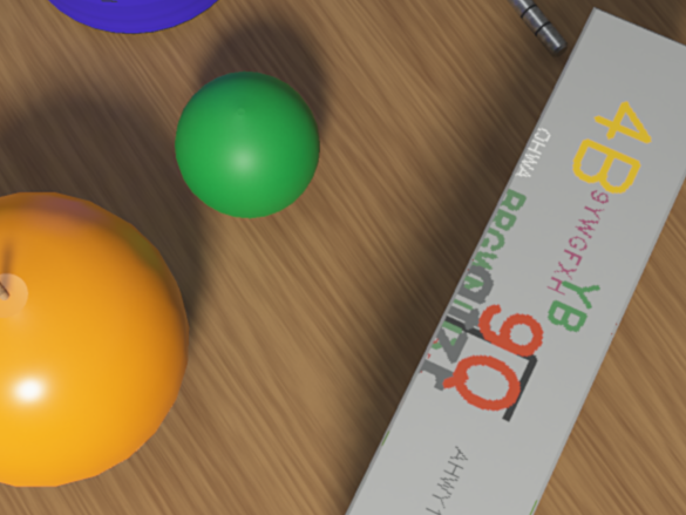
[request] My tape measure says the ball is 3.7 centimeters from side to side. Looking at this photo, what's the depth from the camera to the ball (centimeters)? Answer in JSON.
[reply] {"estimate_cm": 32.4}
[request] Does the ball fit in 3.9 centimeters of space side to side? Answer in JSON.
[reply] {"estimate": true}
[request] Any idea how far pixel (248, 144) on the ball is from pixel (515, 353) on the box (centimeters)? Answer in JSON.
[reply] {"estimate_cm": 10.2}
